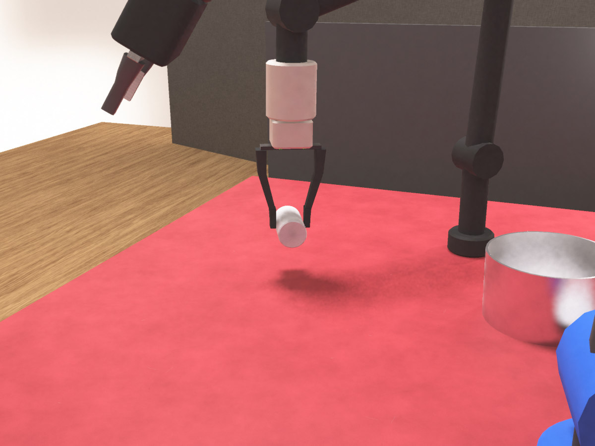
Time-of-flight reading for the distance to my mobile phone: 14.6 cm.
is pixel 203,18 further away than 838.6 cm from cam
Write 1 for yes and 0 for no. 0
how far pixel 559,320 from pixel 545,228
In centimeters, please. 46.2
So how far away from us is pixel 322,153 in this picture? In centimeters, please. 104.3
